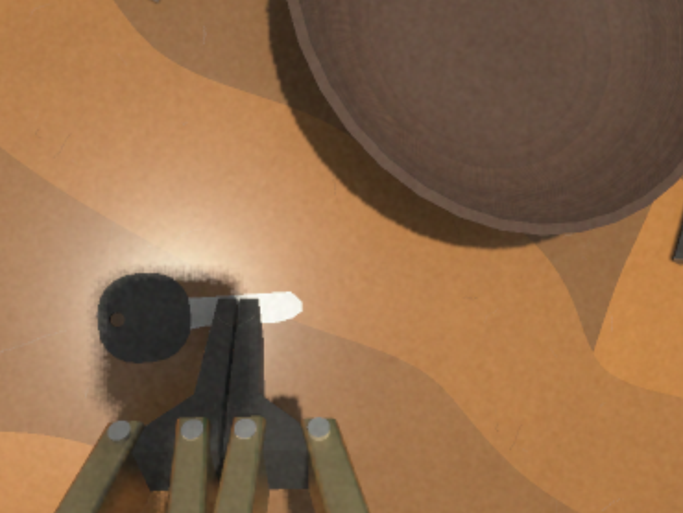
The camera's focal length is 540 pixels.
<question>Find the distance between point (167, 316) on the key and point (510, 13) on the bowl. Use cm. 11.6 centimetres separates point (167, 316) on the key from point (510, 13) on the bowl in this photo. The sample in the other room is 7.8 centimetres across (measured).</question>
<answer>11.6 centimetres.</answer>
